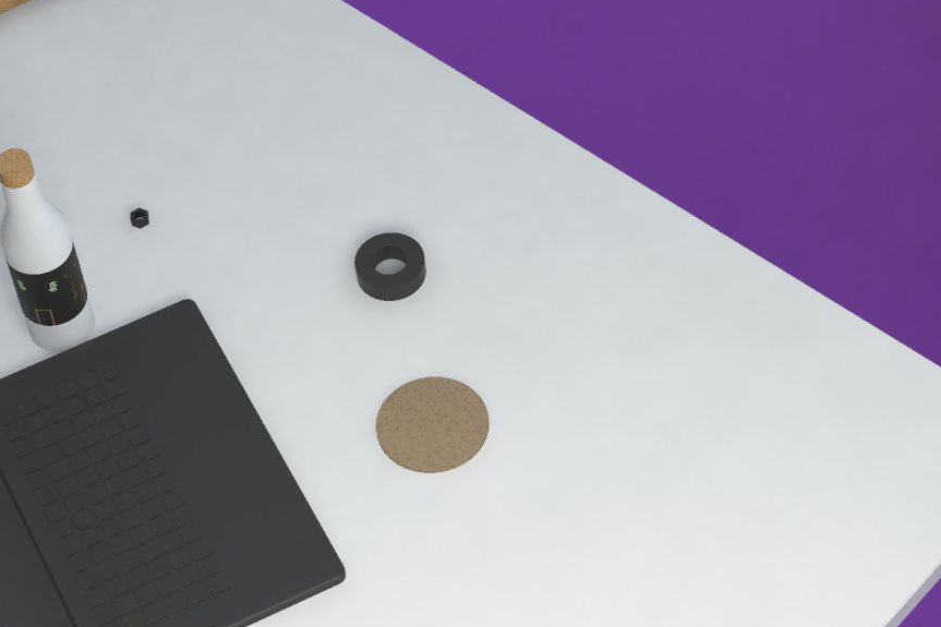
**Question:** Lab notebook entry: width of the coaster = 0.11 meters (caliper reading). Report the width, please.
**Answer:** 0.11 meters.

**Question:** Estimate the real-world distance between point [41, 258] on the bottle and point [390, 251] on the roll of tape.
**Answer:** Approx. 0.37 meters.

